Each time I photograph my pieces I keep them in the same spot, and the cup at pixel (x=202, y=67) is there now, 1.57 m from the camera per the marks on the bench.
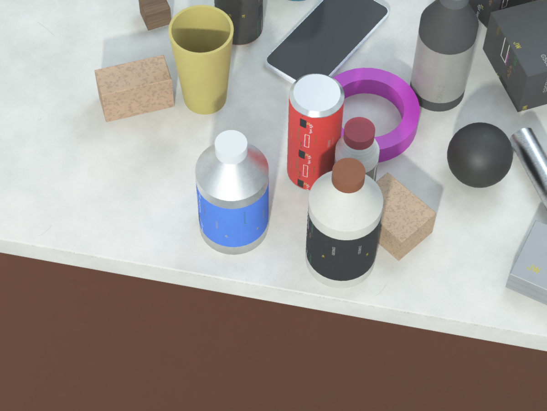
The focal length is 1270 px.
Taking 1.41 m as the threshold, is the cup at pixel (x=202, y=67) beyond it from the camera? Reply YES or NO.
YES.
